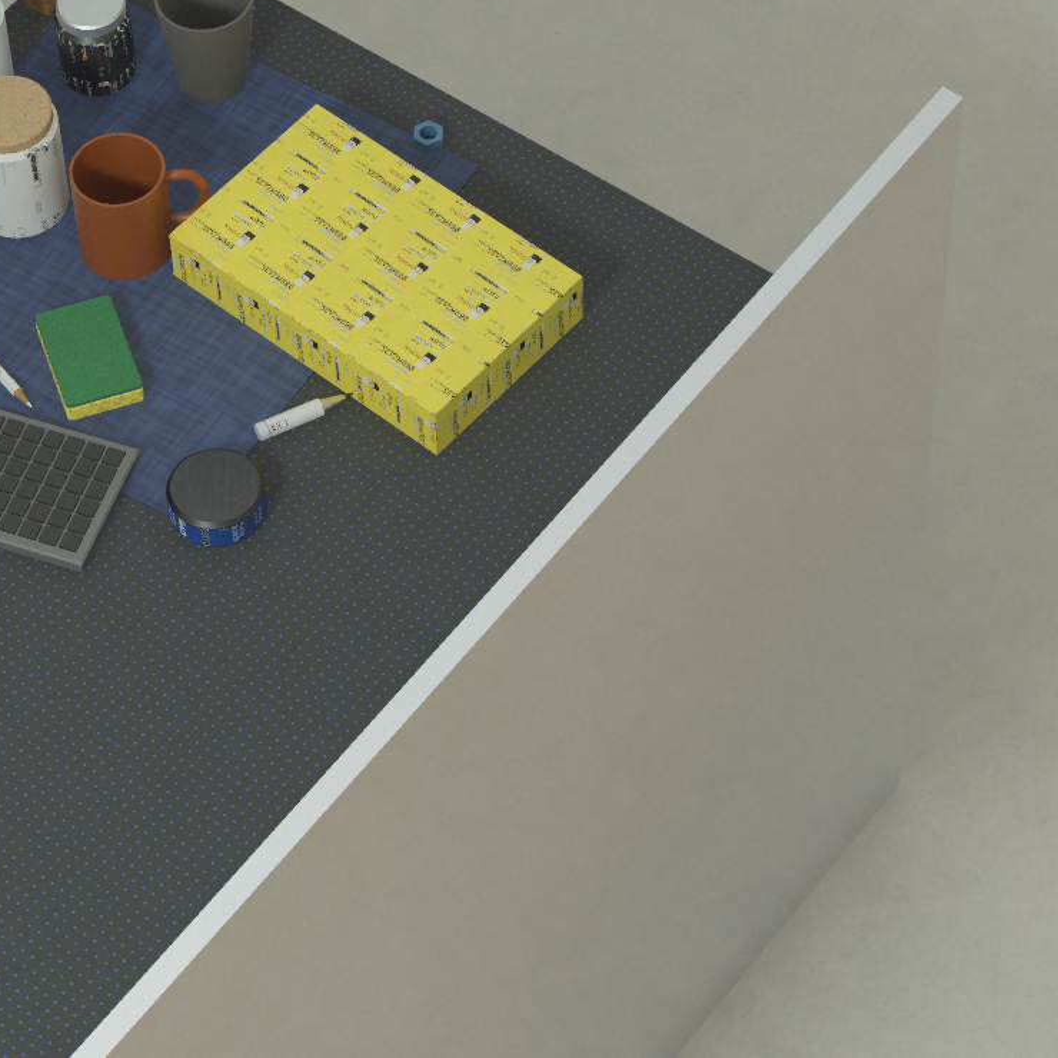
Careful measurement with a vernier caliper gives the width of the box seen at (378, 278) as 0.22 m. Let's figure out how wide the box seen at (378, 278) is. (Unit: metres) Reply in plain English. 0.22 m wide.
